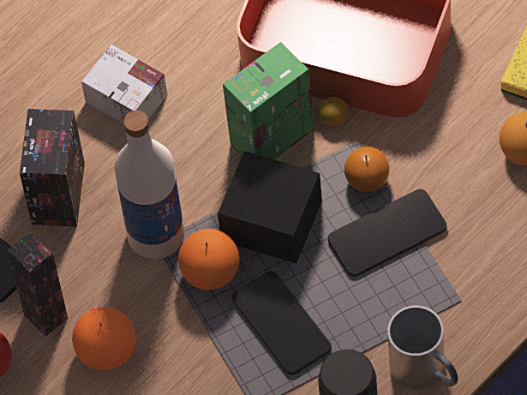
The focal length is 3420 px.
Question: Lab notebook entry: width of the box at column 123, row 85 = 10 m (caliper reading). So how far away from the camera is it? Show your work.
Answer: 10 m can't be right, so I'll go by the picture.
True size ≈ 10.0 cm
Endpoints: (92, 69), (157, 106)
Apparent size = √((157 − 92)² + (106 − 69)²) = 75 px
Depth = focal length × true size / apparent size = 3420 × 10.0 / 75 = 456.0 cm
